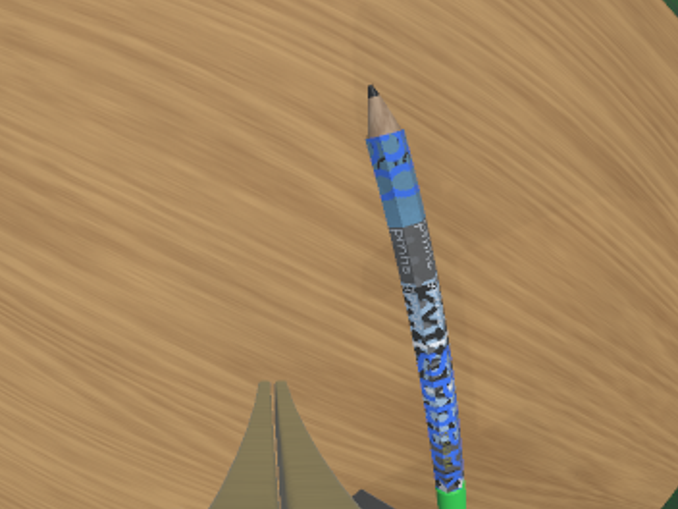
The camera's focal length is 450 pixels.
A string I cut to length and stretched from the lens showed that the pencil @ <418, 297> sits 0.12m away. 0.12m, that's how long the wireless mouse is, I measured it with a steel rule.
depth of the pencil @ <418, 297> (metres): 0.12
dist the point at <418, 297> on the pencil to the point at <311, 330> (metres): 0.03
